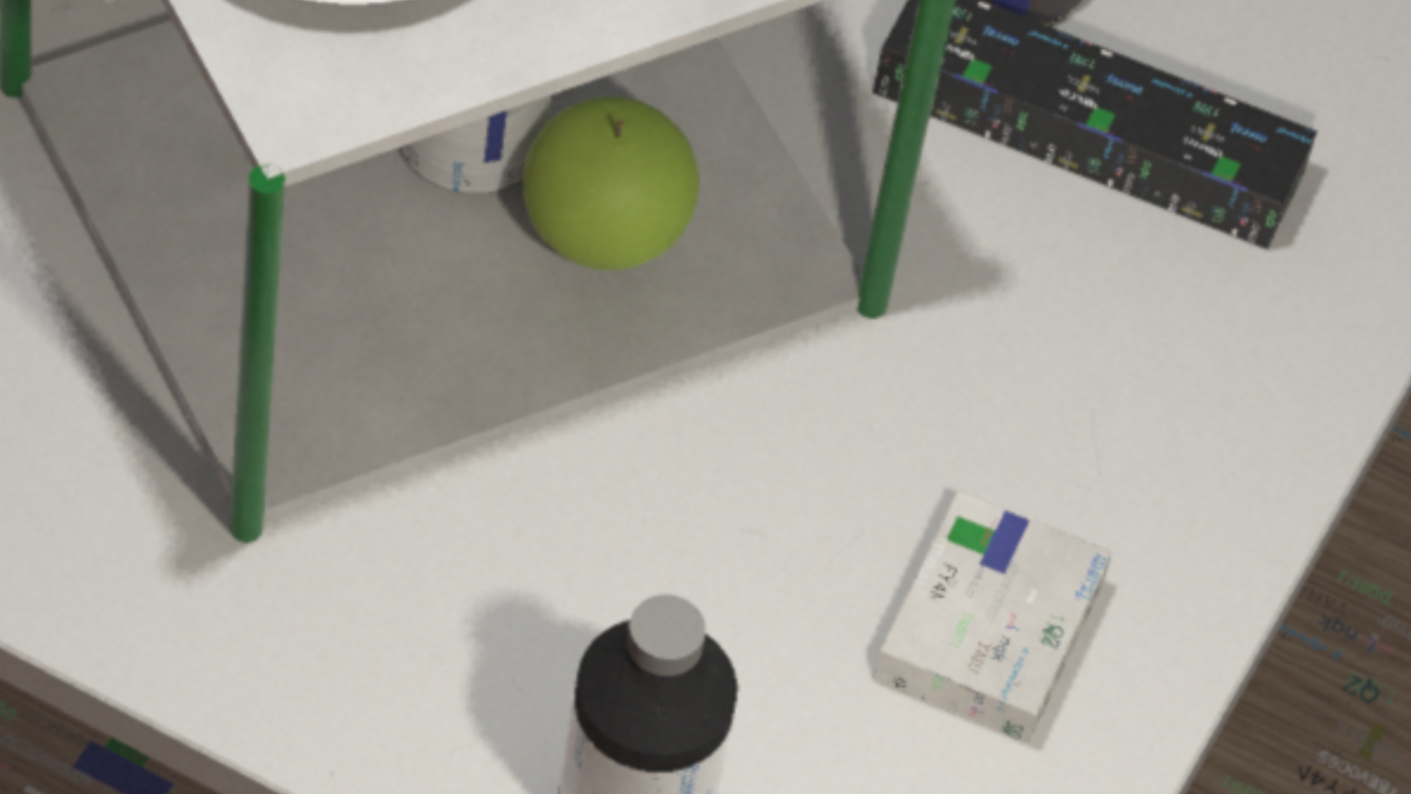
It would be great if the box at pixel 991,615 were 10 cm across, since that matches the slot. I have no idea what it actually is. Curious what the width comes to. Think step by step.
Distance from the camera ≈ 239.5 cm
Opposite edges: (913, 582), (1070, 648)
Apparent size = √((1070 − 913)² + (648 − 582)²) = 170 px
Focal length ≈ 5670 px
Physical size = distance from the camera × apparent size ÷ focal length = 239.5 × 170 ÷ 5670 = 7.2 cm
